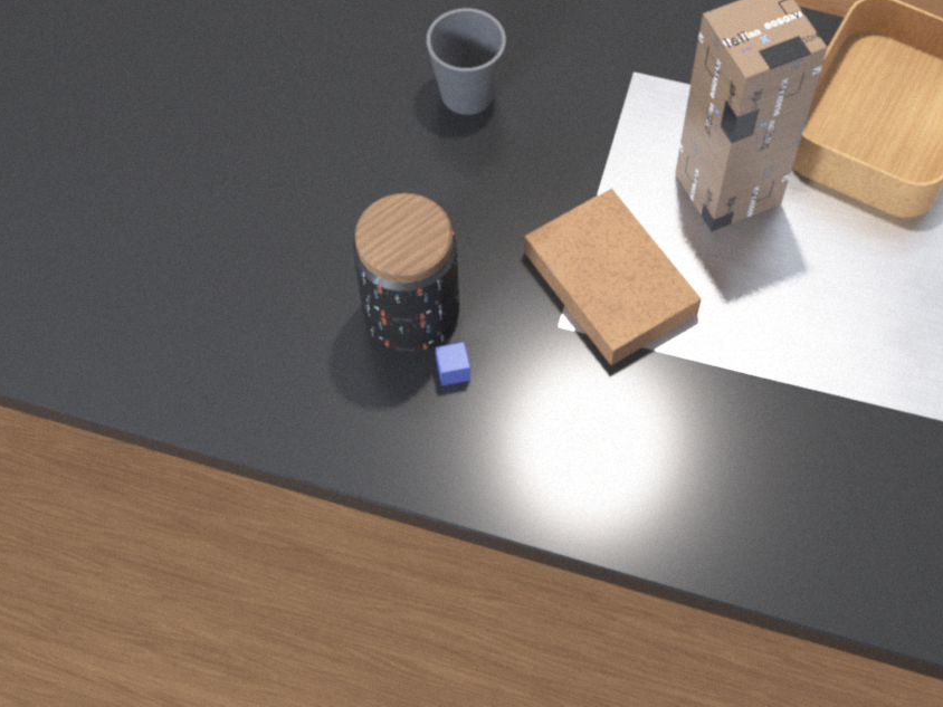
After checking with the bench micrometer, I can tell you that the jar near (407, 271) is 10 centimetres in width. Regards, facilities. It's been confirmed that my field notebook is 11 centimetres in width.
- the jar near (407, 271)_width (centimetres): 10
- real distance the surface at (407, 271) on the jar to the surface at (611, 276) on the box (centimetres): 25.6
